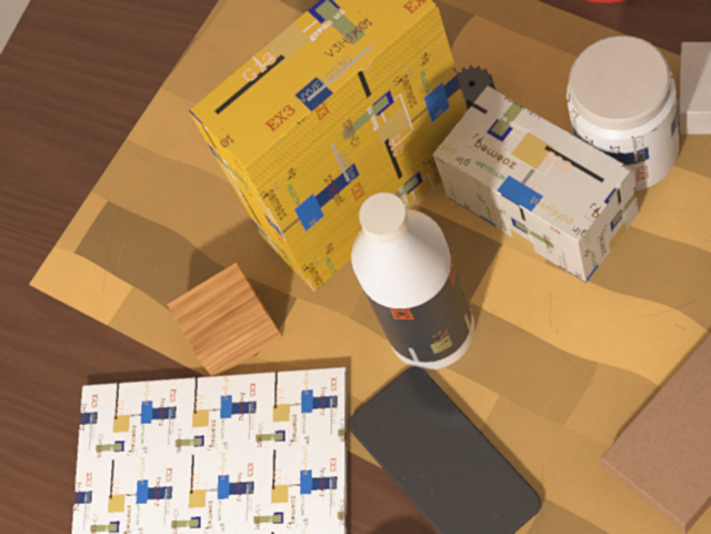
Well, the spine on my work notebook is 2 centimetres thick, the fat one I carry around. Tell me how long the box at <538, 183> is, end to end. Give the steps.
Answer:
Depth: about 124.6 cm
Endpoints: (452, 129), (621, 234)
Size in the image = sqrt((621 - 452)^2 + (234 - 129)^2) = 199 px
Focal length: about 1700 px
Real size = depth * size in the image / focal length = 124.6 * 199 / 1700 = 14.6 cm
